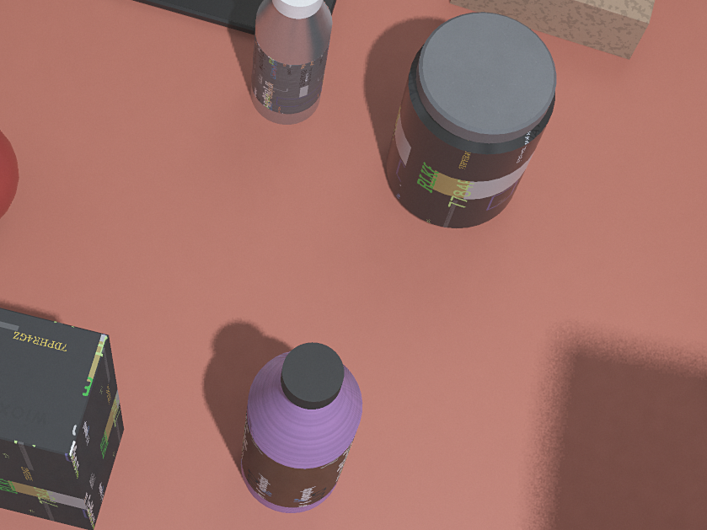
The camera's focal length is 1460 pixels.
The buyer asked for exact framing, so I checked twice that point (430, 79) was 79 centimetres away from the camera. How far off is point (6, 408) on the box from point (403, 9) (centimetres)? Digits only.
41.8

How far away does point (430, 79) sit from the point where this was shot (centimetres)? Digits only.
79

